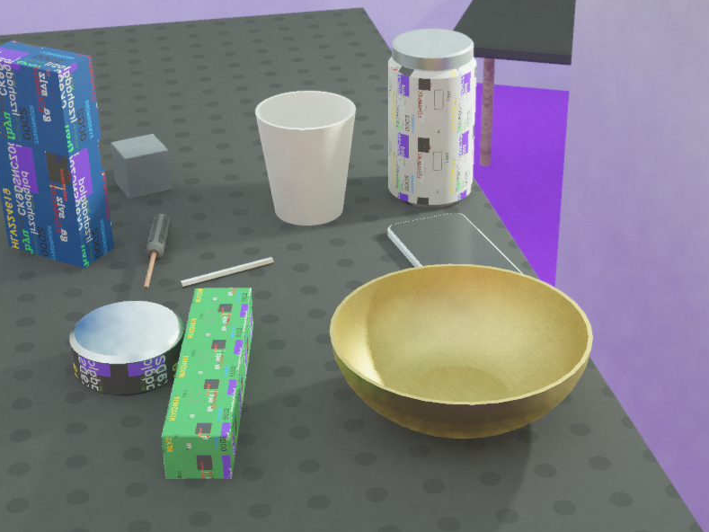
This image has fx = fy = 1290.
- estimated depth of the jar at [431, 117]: 1154 mm
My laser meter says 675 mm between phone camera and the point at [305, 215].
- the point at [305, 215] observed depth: 675 mm
